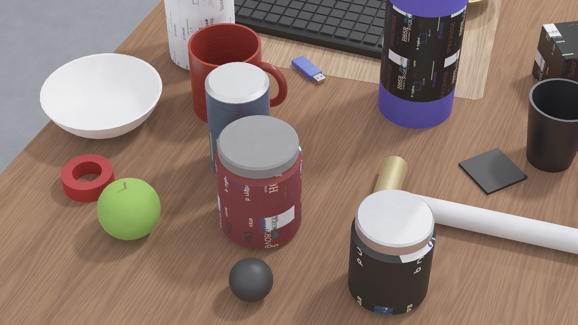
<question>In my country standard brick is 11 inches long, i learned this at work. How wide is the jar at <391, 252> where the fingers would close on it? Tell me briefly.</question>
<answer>I'd estimate 3 inches.</answer>
